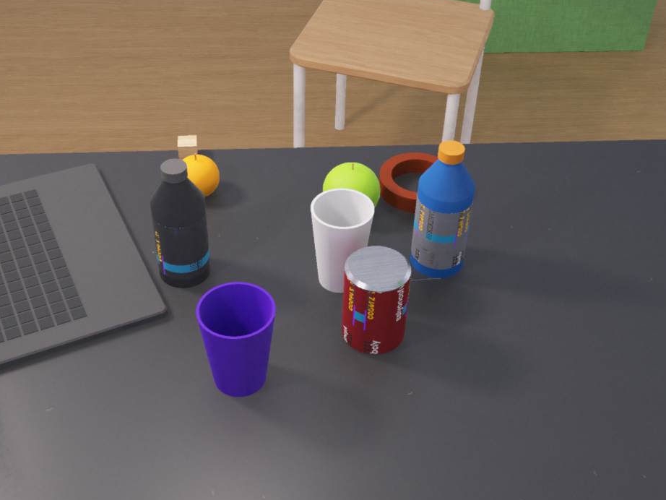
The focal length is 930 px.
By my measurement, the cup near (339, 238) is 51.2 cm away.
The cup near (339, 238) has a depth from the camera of 51.2 cm.
